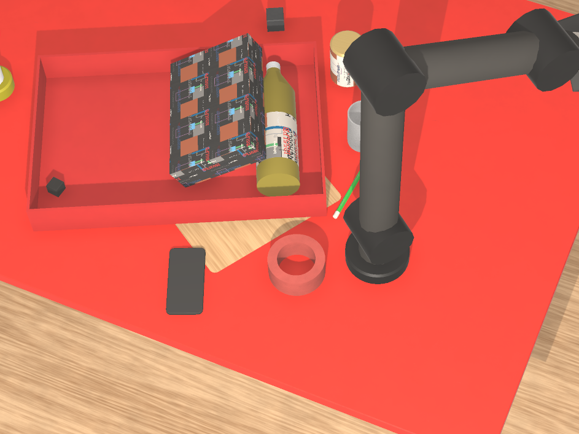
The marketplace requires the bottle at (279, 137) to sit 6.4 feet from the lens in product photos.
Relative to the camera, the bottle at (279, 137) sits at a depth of 9.1 feet.
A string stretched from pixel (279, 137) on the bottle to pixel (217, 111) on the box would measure 0.5 feet.
